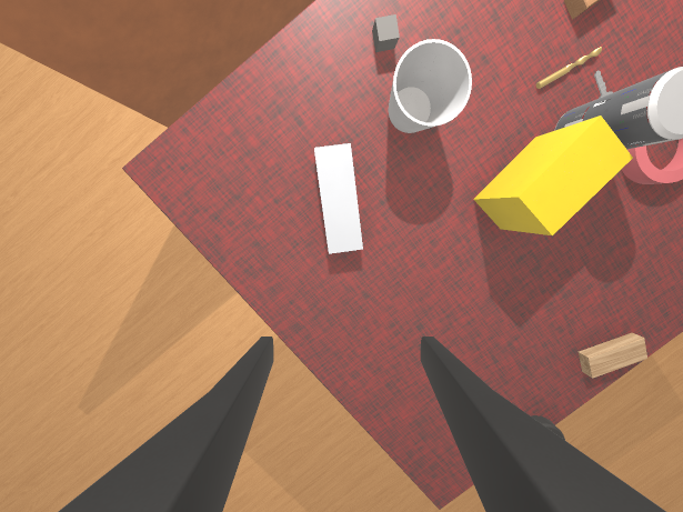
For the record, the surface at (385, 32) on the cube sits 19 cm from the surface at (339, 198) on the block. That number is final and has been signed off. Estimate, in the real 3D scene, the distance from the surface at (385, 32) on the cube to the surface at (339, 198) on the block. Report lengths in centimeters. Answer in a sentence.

A straight line from the surface at (385, 32) on the cube to the surface at (339, 198) on the block would be 19 cm long.

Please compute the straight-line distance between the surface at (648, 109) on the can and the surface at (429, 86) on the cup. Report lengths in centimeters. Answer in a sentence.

The segment joining the surface at (648, 109) on the can and the surface at (429, 86) on the cup has a length of 20.5 cm.

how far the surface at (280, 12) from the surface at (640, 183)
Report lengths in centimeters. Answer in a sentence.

The direct distance between the surface at (280, 12) and the surface at (640, 183) works out to 72.5 cm.

